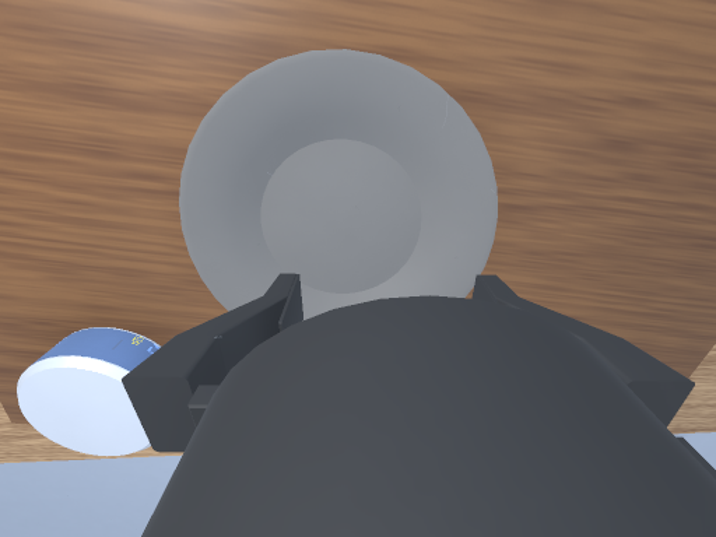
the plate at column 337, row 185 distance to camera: 16.6cm
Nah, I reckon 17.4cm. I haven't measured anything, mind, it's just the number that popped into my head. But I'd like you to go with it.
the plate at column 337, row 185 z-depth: 16.6cm
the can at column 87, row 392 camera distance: 18.5cm
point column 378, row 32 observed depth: 14.1cm
